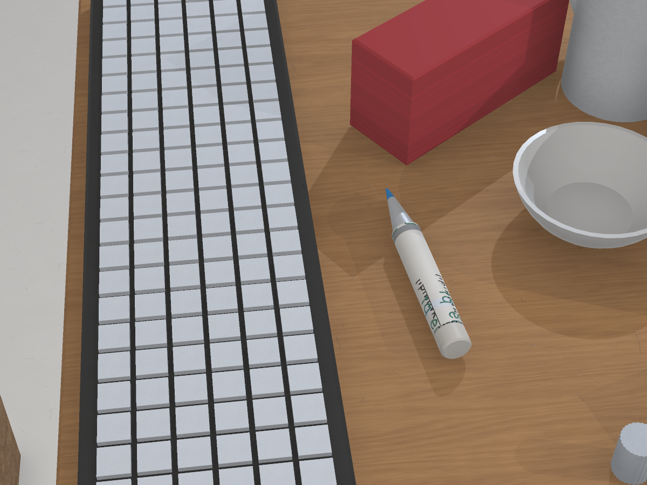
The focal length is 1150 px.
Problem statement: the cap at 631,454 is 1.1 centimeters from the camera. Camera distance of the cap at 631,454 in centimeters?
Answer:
About 54.1 centimeters, going by the photo. Is 1.1 centimeters a typo?
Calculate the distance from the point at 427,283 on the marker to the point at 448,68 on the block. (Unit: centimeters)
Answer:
Looks like 13.9 centimeters.
